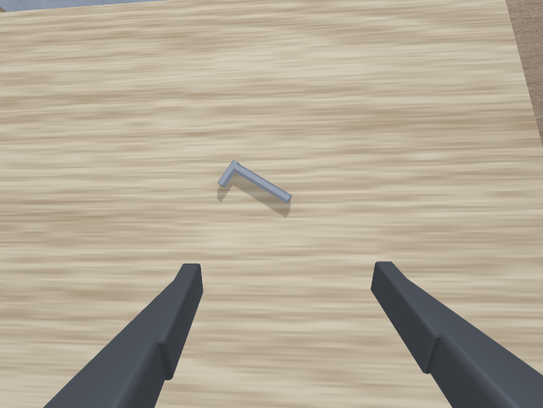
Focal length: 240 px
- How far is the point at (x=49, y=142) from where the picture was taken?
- 18.9 cm
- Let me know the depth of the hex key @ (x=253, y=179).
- 16.4 cm
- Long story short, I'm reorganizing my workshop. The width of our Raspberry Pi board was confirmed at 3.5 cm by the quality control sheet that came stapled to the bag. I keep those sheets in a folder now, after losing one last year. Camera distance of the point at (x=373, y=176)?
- 16.5 cm
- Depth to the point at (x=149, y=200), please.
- 17.3 cm
